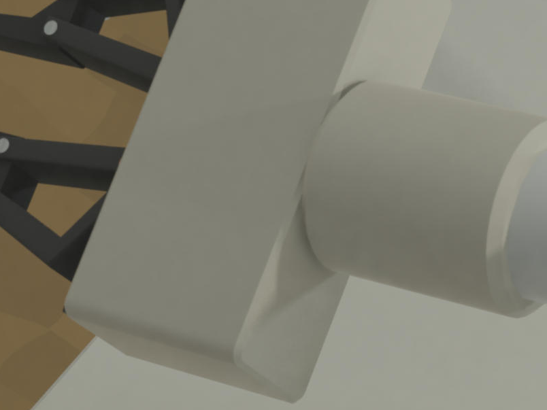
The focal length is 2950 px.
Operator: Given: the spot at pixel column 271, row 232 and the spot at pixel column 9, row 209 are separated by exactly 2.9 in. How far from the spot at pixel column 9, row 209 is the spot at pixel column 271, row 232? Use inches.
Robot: 2.9
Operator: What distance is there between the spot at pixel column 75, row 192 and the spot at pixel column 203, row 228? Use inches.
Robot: 46.6
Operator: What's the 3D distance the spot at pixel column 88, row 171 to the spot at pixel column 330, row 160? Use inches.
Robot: 2.7
